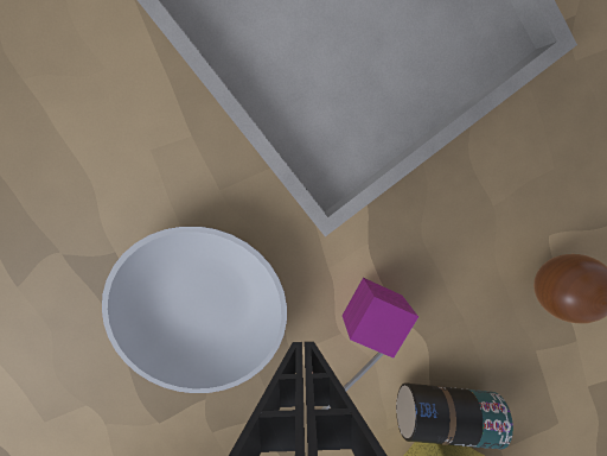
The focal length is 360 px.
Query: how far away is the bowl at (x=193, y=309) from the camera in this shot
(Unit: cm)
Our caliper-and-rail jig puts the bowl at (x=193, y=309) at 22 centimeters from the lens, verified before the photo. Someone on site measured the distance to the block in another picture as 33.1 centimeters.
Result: 22
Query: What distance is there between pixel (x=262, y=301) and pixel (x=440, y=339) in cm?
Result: 12.2
